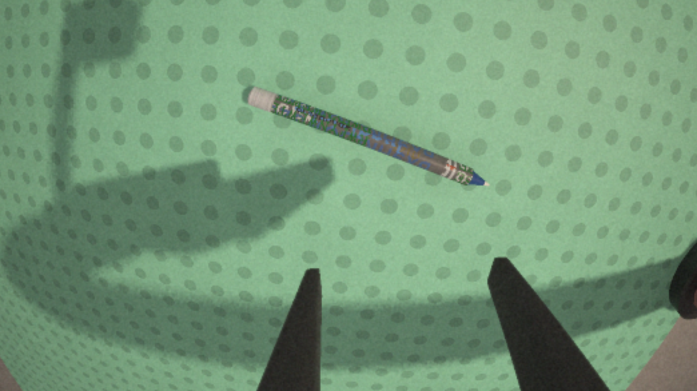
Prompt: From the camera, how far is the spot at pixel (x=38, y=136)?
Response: 8.5 in

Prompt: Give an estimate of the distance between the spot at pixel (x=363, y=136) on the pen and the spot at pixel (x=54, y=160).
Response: 9 in

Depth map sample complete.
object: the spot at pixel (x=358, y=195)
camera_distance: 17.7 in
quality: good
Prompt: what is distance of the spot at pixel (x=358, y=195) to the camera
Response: 17.7 in

